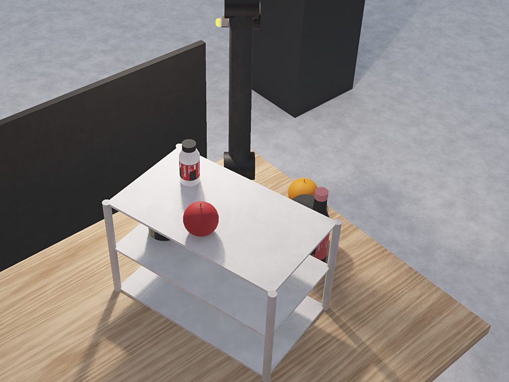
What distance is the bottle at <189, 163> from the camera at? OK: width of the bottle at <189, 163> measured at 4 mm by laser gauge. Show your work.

4 mm can't be right, so I'll go by the picture.
True size ≈ 4.3 cm
Edges: (178, 163), (199, 162)
Apparent size = √((199 - 178)² + (163 - 162)²) = 21 px
Focal length ≈ 740 px
Distance from the camera = focal length · true size / apparent size = 740 · 4.3 / 21 = 151.5 cm
